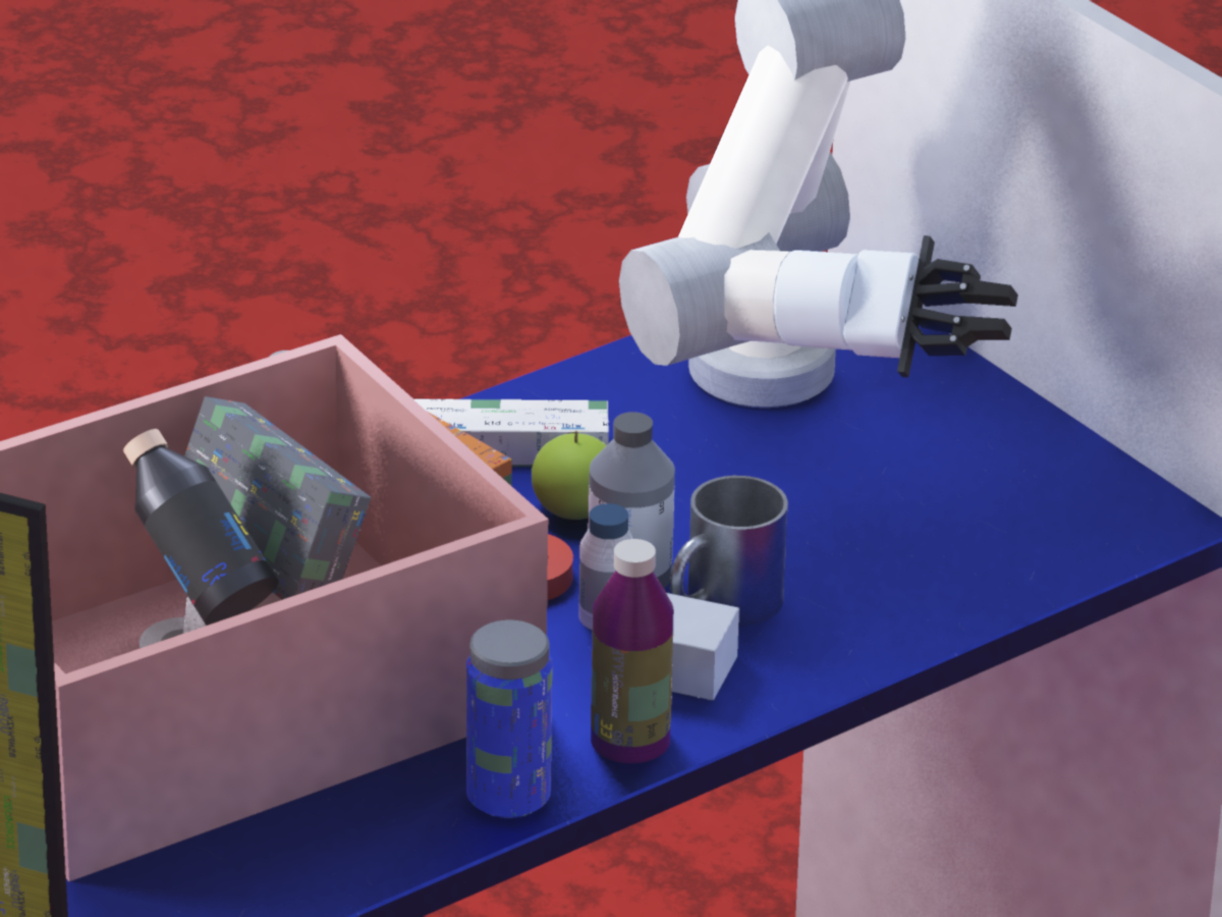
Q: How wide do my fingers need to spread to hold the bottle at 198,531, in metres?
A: The true width of the bottle at 198,531 is 0.06m.
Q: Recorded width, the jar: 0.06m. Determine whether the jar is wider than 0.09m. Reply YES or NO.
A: NO
